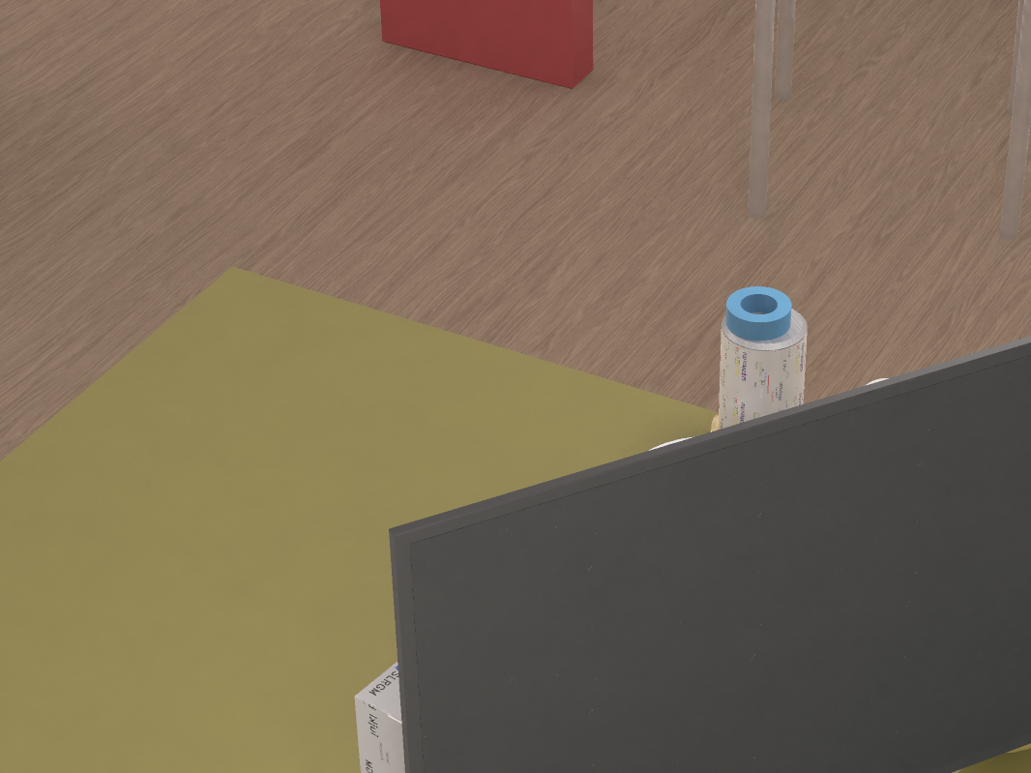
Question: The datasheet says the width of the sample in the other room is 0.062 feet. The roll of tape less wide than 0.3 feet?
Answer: yes

